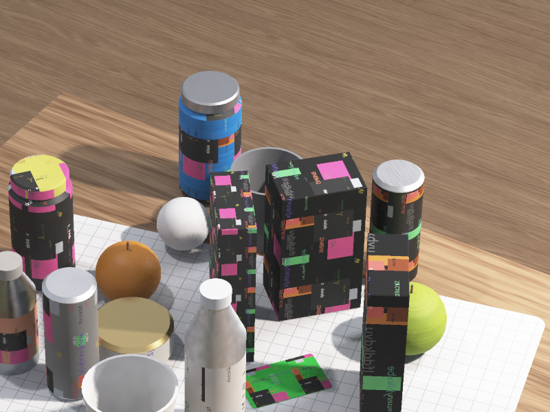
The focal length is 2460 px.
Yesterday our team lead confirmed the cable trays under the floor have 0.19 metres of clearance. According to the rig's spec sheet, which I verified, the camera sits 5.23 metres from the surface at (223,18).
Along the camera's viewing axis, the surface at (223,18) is 5.23 metres out.
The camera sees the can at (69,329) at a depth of 3.04 metres.
